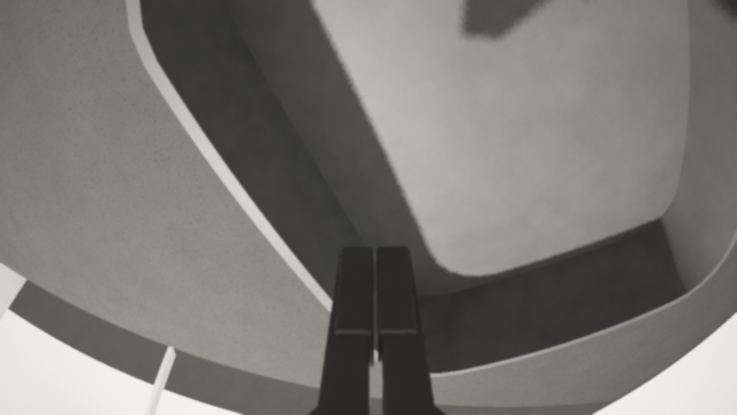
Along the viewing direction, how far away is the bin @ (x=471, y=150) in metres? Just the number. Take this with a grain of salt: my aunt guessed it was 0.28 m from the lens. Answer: 0.192
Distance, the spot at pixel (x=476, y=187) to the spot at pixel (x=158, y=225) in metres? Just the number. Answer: 0.246
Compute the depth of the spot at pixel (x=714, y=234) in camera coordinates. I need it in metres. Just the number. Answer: 0.154
